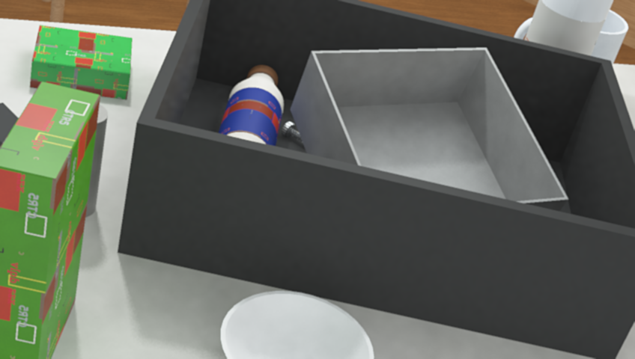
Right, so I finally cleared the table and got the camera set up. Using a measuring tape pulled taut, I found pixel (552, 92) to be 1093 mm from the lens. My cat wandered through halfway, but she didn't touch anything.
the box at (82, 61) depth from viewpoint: 1038 mm
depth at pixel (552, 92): 1093 mm
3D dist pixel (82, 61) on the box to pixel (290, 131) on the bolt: 214 mm
